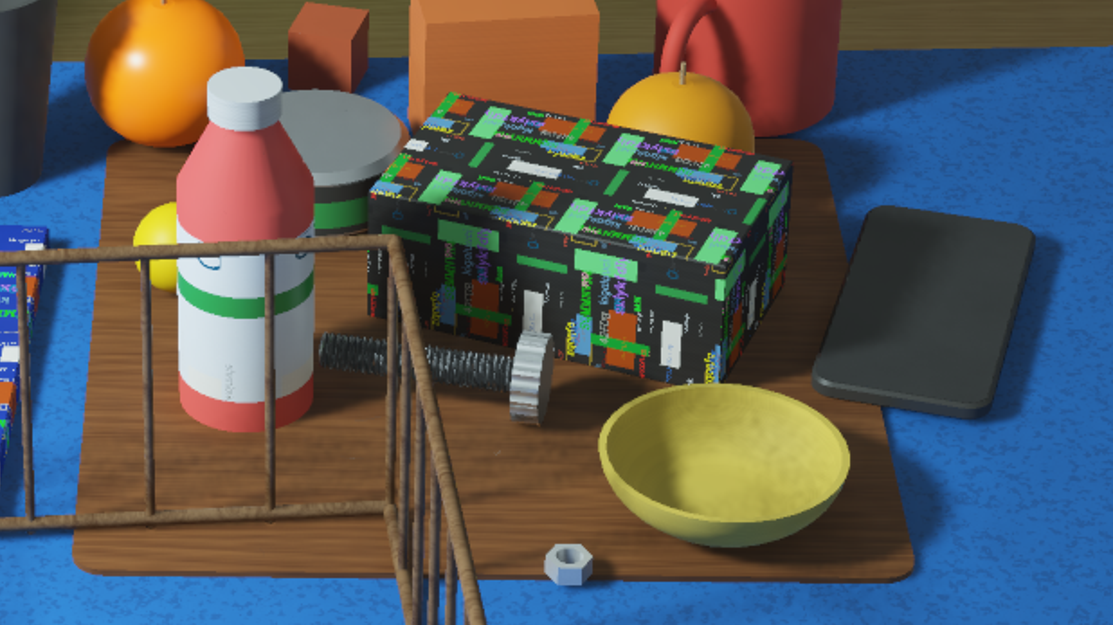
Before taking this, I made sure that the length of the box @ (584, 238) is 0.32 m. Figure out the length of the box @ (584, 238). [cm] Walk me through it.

Actual size ~ 32.0 cm (as stated)
Answer: 32.0 cm
